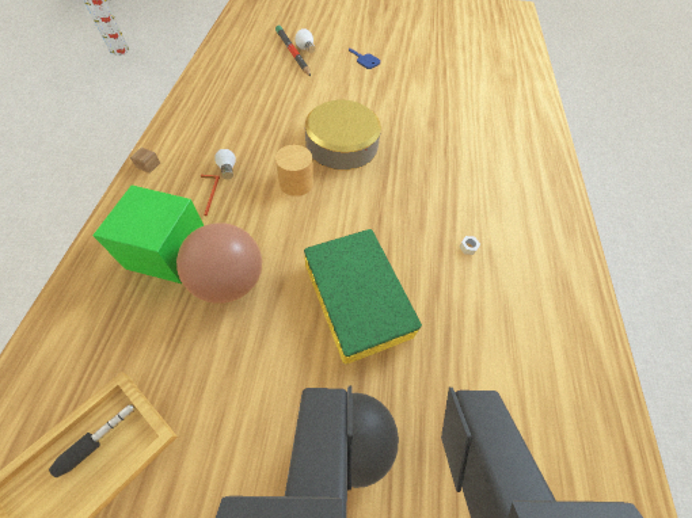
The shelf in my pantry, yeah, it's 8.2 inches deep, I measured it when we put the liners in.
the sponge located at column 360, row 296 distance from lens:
11.5 inches.
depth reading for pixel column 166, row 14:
80.1 inches.
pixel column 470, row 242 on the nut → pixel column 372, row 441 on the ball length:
8.7 inches.
